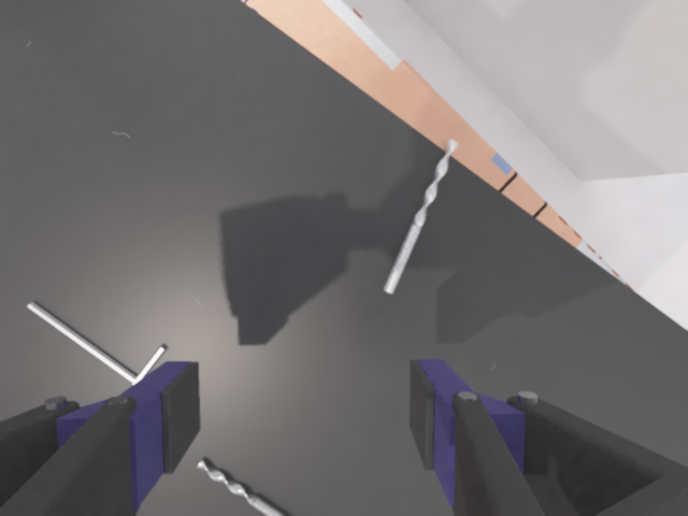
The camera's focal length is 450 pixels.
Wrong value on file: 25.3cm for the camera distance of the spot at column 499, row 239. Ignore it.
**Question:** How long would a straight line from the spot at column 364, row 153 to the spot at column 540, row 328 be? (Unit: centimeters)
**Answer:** around 10.8cm

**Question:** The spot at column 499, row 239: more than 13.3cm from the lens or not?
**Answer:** yes

